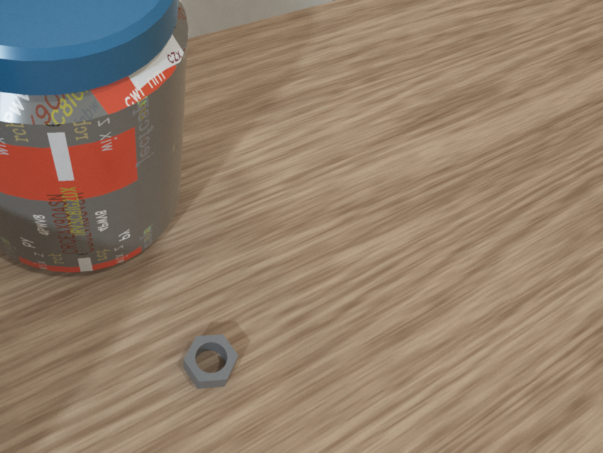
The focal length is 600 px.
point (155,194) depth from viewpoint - 201 mm
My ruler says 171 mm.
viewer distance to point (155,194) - 171 mm
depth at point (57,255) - 172 mm
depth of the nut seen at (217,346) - 179 mm
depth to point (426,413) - 186 mm
